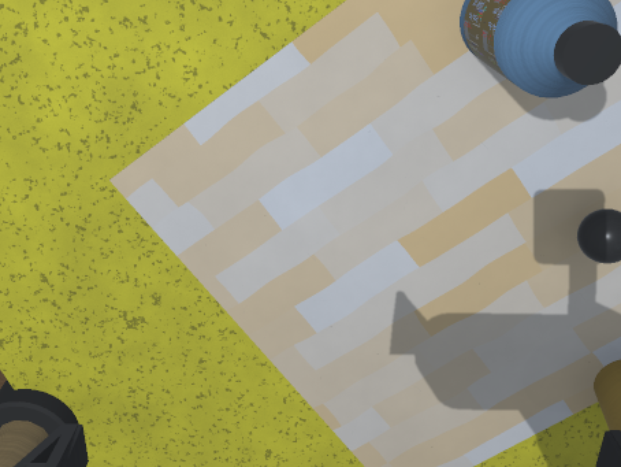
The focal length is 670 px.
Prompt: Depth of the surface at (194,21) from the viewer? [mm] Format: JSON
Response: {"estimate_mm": 480}

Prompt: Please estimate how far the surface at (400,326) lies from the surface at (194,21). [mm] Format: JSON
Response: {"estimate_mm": 303}

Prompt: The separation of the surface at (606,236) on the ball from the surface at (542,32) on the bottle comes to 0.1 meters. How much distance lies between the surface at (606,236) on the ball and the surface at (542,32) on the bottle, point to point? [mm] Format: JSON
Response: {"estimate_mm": 100}

